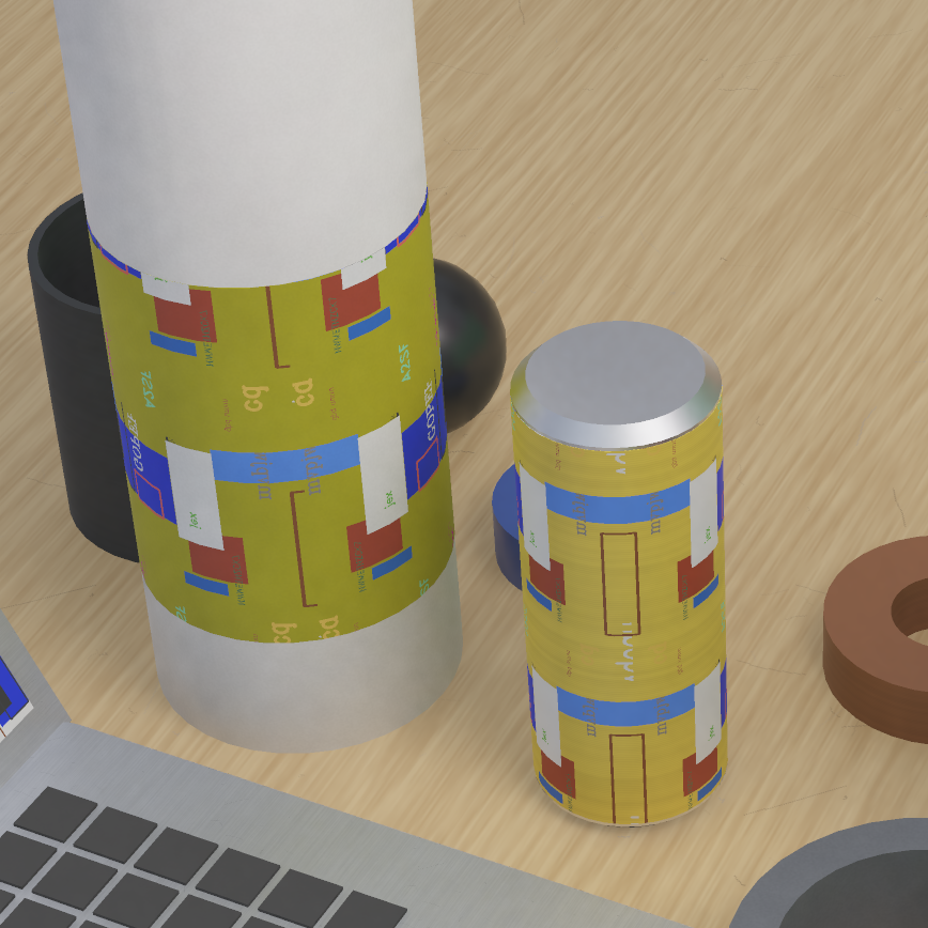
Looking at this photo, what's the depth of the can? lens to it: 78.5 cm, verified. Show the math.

Distance from the camera ≈ 78.5 cm (as stated)
No estimate is needed, so the answer is 78.5 cm.
